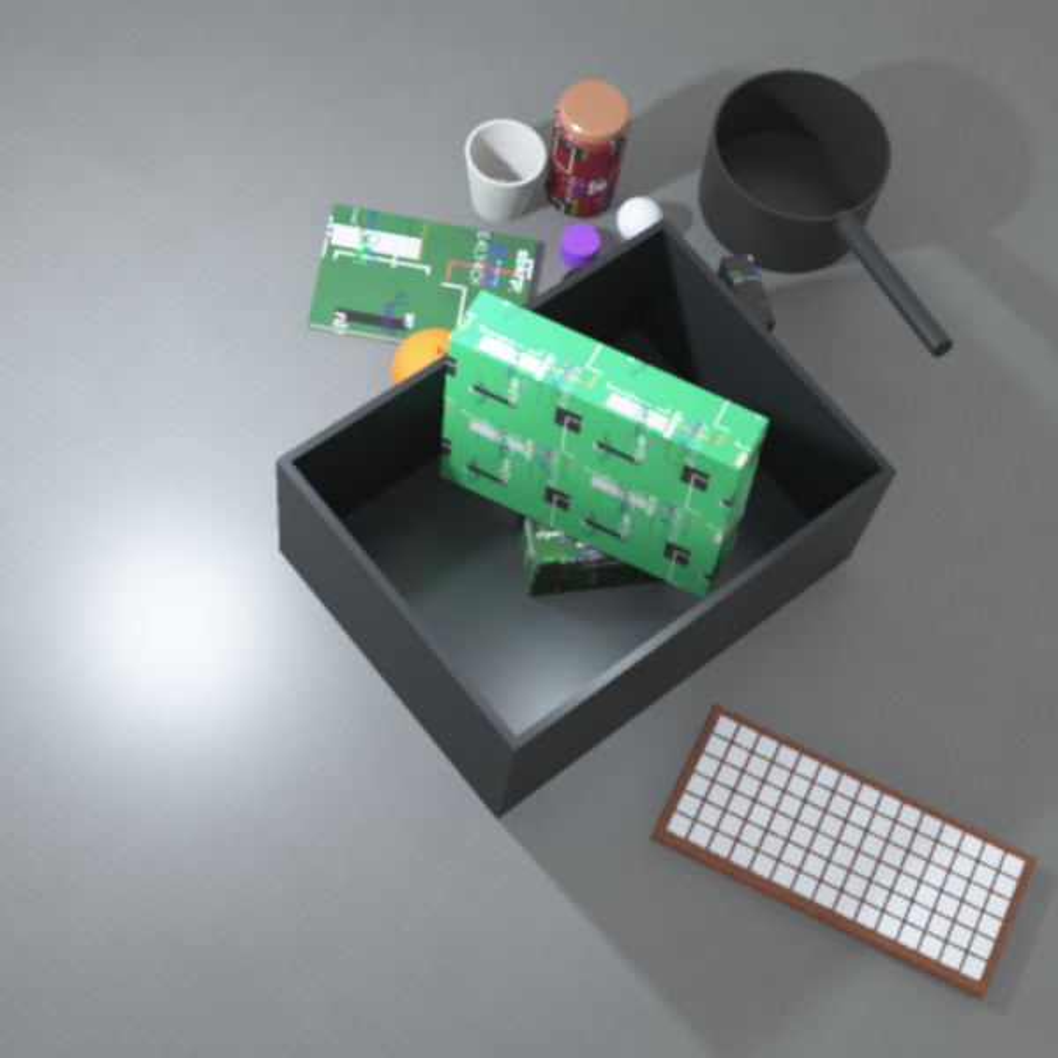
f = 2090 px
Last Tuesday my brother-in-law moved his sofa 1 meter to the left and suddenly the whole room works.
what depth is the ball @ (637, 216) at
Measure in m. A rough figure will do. ~1.9 meters
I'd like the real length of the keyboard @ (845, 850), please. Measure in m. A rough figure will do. ~0.3 meters
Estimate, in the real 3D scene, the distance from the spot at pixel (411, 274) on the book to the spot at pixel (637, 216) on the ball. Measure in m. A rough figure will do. ~0.2 meters
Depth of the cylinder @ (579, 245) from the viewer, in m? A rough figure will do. ~1.9 meters
